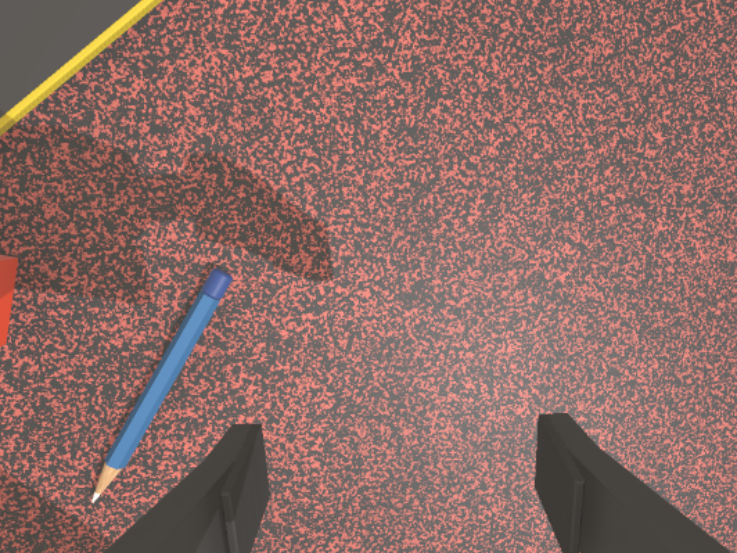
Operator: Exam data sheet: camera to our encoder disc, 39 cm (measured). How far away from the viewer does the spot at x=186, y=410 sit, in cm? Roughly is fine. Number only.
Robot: 24
